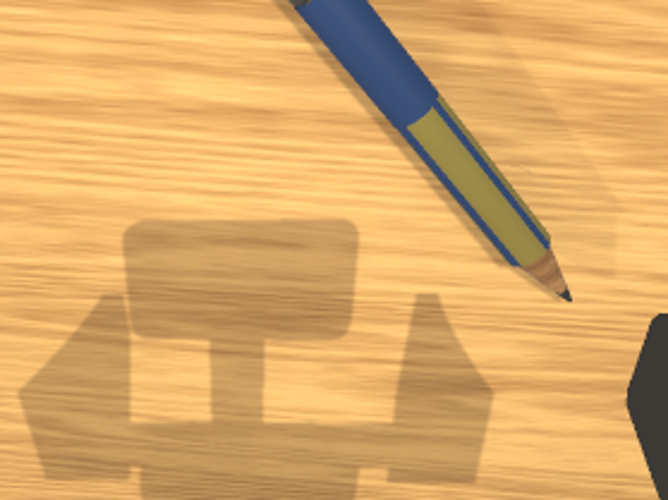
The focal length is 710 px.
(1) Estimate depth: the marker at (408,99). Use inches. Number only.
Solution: 6.7
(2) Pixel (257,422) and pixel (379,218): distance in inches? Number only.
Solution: 3.8
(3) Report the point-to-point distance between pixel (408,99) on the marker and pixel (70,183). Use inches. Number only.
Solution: 3.8
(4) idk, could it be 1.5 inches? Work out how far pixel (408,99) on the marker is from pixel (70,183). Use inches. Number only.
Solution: 3.8
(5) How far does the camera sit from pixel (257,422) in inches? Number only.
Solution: 10.1
